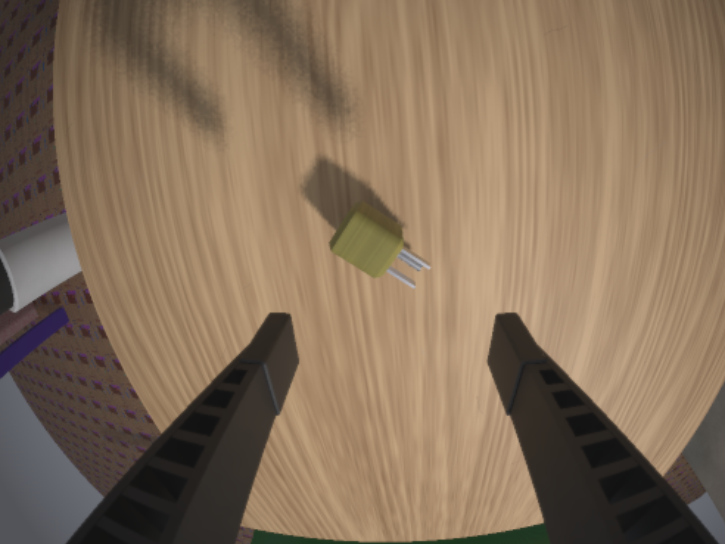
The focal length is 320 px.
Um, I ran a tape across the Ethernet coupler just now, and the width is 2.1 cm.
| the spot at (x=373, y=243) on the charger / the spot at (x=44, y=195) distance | 204 cm |
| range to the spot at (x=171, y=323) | 22.1 cm |
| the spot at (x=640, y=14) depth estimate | 10.1 cm |
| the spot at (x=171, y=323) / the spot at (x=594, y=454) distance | 26.2 cm |
